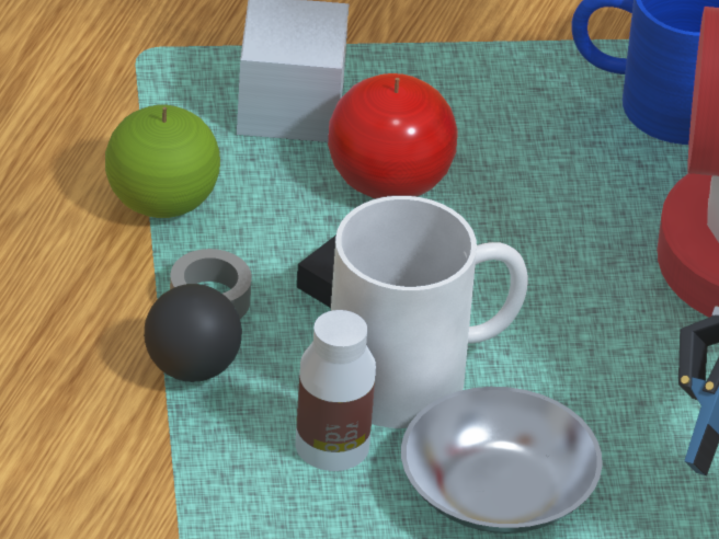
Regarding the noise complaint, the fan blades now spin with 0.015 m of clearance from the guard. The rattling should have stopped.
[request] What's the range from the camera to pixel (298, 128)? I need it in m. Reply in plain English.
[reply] Close to 3.32 m.
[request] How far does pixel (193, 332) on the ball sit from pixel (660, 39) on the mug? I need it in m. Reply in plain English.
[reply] My estimate is 0.37 m.
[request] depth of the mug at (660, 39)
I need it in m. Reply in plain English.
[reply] Its depth is about 3.3 m.
